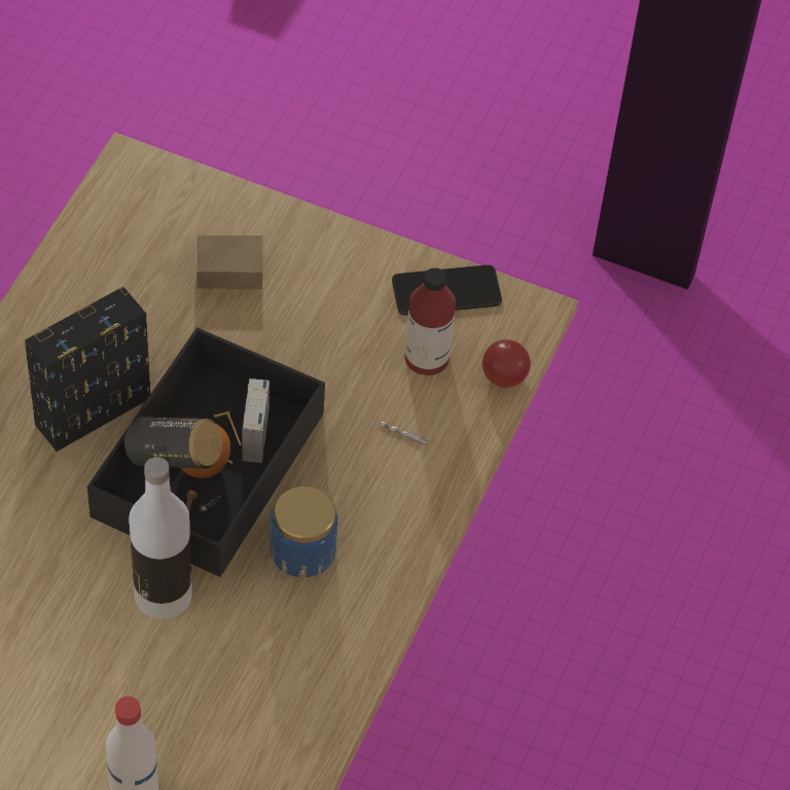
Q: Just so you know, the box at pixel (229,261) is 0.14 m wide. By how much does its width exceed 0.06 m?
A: 0.08 m
